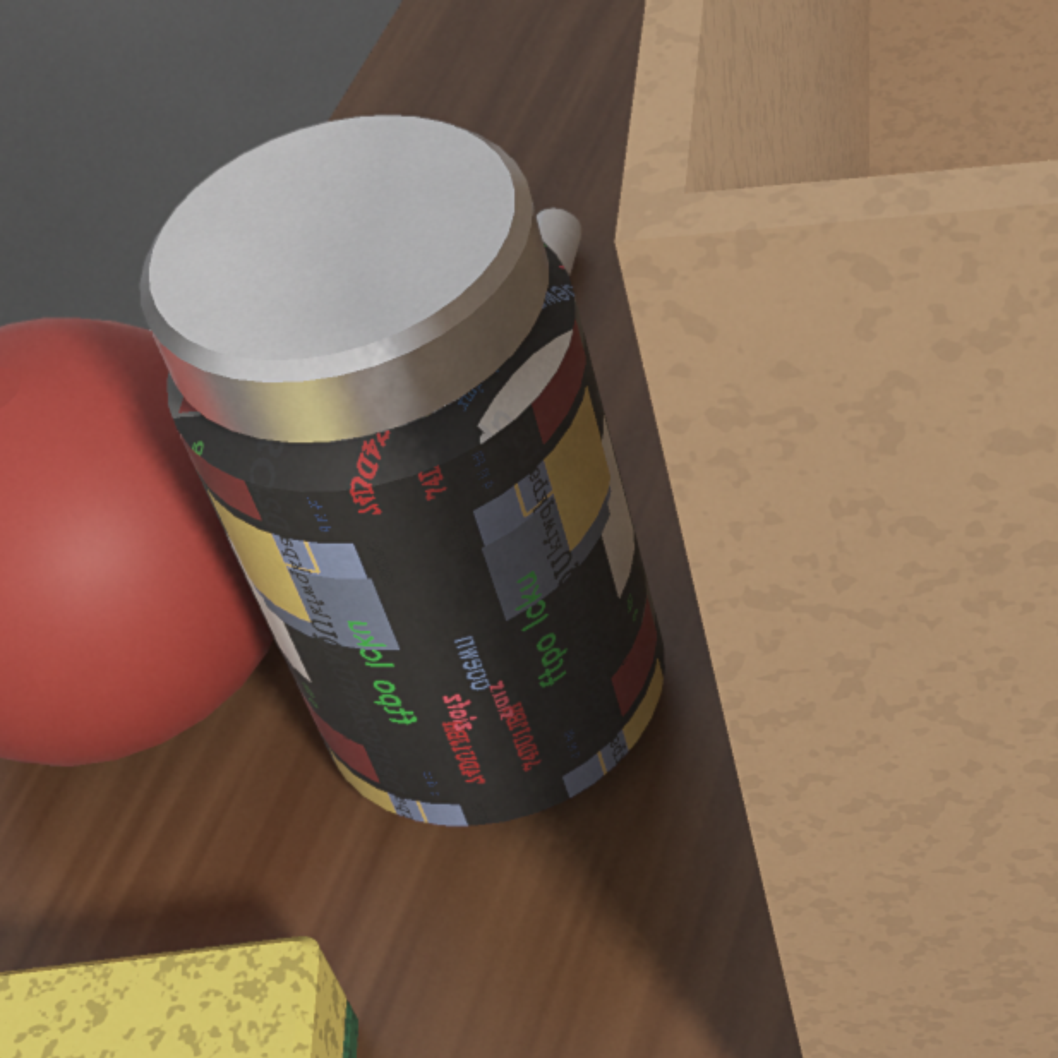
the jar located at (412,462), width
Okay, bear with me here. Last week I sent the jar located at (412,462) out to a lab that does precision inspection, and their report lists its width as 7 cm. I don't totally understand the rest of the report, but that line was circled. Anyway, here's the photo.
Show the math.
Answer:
Real span = 7.0 cm (from the question)
There's nothing to calculate: the width is 7.0 cm.
